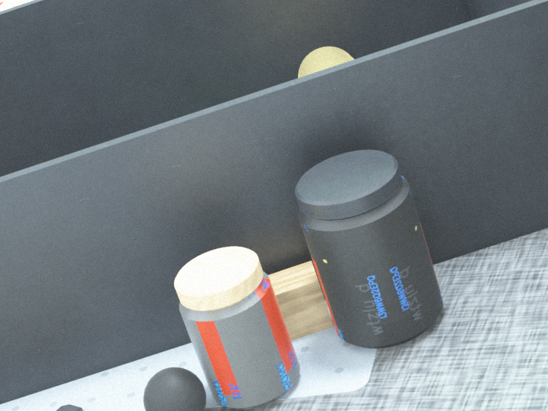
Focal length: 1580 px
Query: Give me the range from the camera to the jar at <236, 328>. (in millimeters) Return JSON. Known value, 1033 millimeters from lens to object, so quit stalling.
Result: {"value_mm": 1033}
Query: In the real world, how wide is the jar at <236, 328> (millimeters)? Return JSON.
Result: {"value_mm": 63}
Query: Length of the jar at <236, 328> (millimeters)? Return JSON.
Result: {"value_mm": 110}
